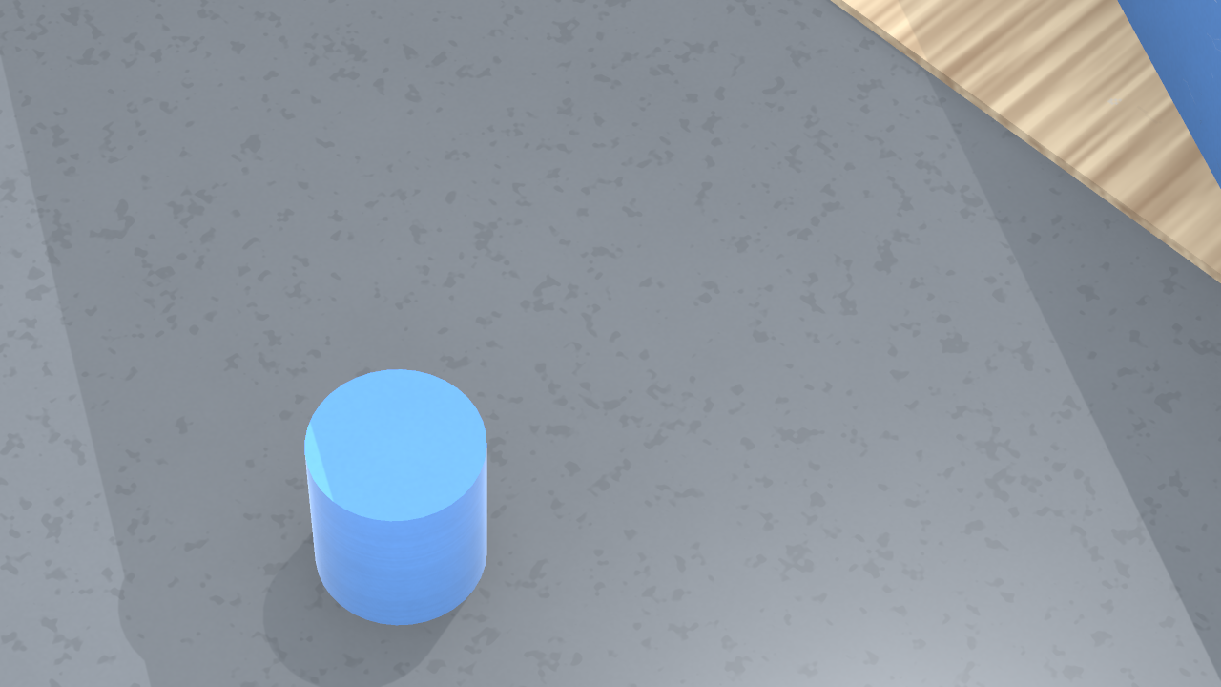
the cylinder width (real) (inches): 0.9
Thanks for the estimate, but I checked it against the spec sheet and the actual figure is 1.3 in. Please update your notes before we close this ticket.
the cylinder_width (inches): 1.3
